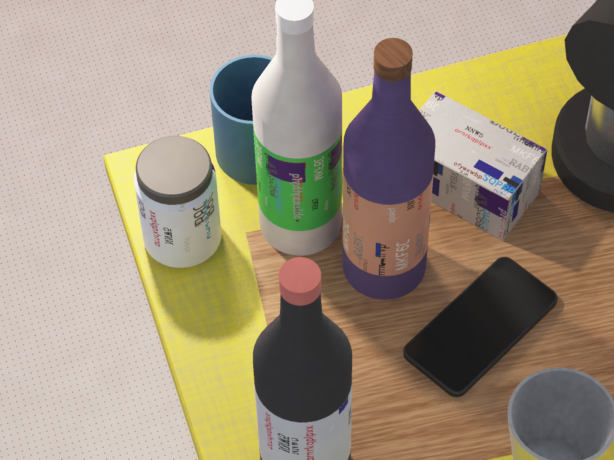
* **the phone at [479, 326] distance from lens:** 158 centimetres
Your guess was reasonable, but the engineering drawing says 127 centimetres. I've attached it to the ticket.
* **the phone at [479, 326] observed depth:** 127 centimetres
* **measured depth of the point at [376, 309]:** 129 centimetres
